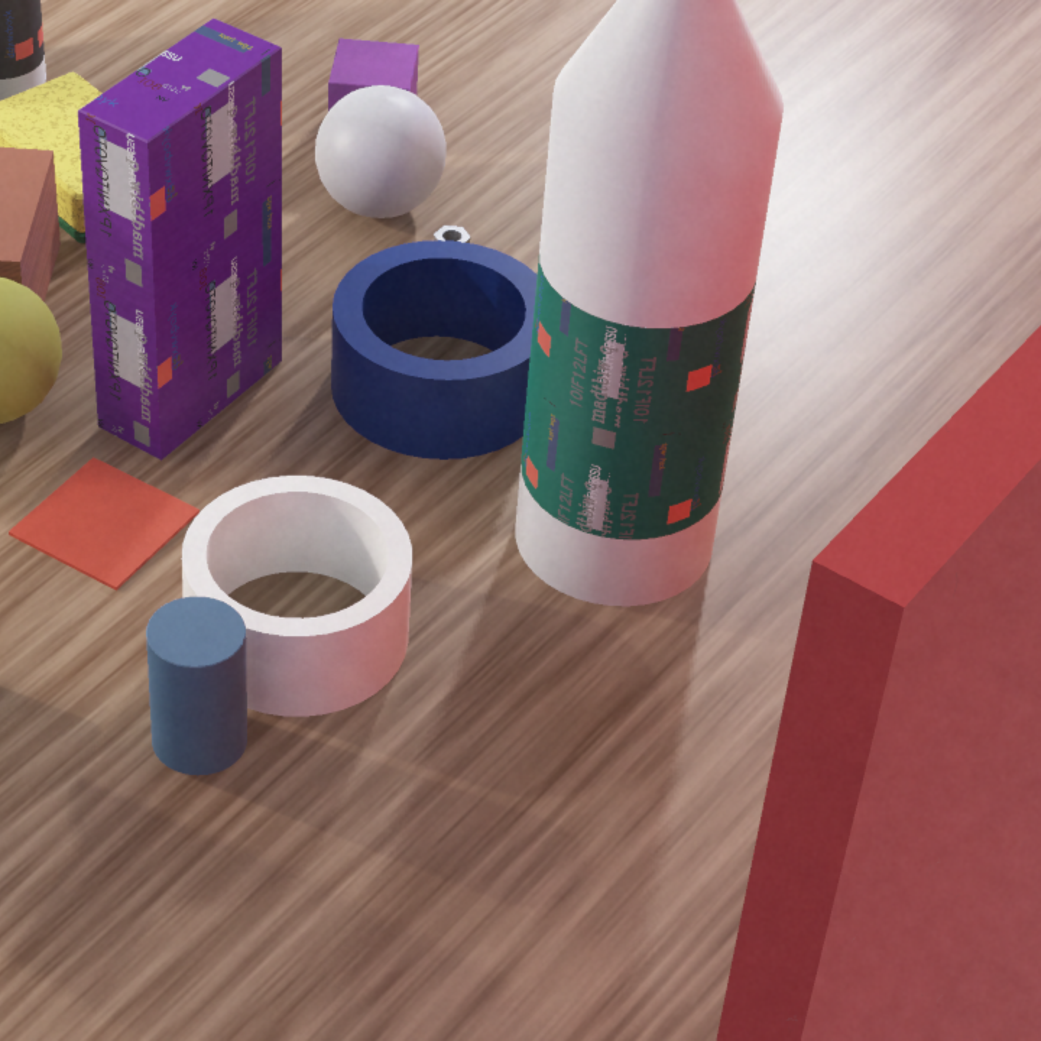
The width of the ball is 2.6 in.
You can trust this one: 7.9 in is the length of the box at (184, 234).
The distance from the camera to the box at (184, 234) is 46.4 in.
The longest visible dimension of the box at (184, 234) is 7.9 in.
